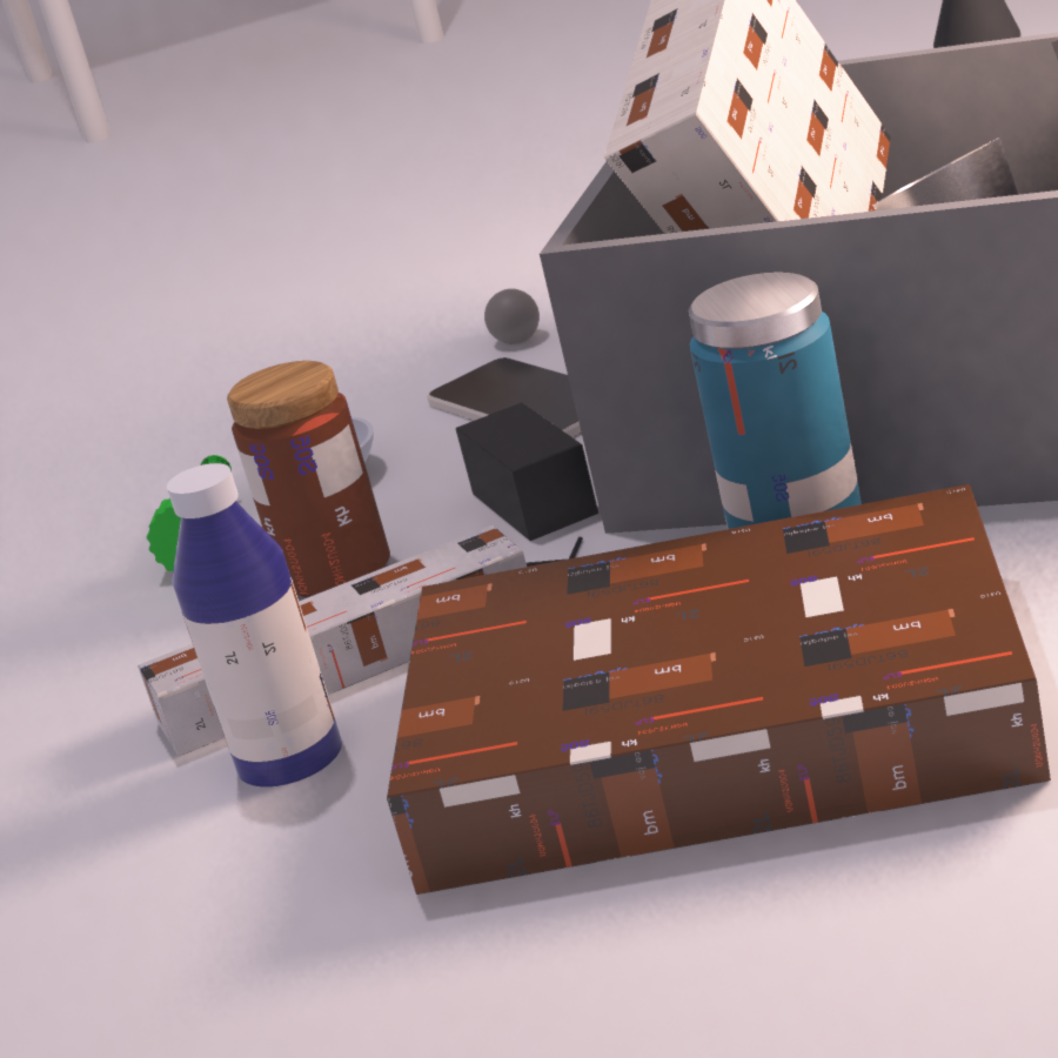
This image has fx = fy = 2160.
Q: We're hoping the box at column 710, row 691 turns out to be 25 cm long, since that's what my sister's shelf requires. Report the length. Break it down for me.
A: Depth ≈ 95.2 cm
Edges: (396, 744), (1019, 630)
Apparent span = √((1019 - 396)² + (744 - 630)²) = 633 px
Actual span = depth × apparent span / focal length = 95.2 × 633 / 2160 = 27.9 cm
